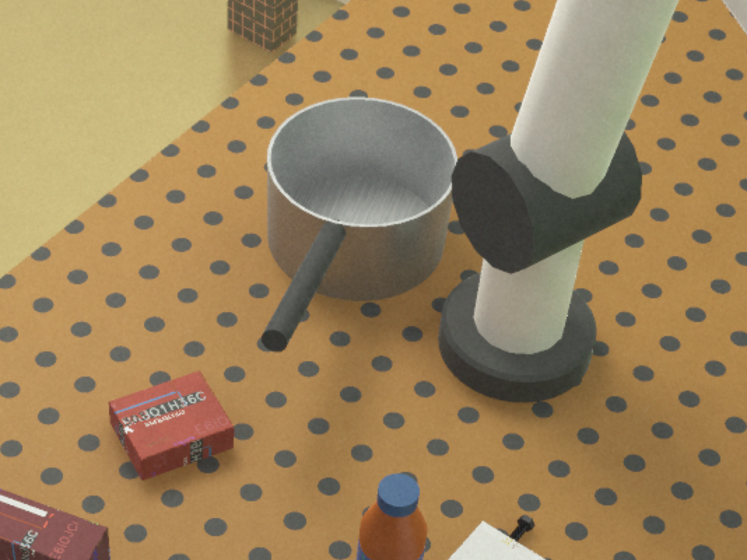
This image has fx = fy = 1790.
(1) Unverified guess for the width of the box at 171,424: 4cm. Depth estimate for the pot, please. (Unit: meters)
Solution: approximately 1.7 m
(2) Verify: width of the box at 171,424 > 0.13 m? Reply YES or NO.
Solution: NO
